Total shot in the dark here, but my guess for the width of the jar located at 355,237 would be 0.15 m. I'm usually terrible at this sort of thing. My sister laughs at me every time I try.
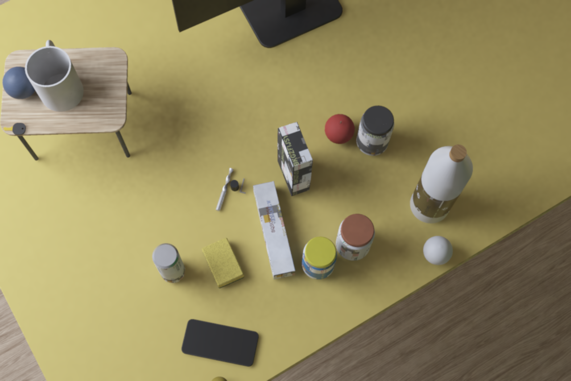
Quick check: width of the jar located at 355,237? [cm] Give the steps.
Depth ≈ 170.6 cm
Edge pixels: (338, 231), (371, 242)
Size in the image = √((371 - 338)² + (242 - 231)²) = 35 px
Focal length ≈ 830 px
Actual size = depth × size in the image / focal length = 170.6 × 35 / 830 = 7.2 cm
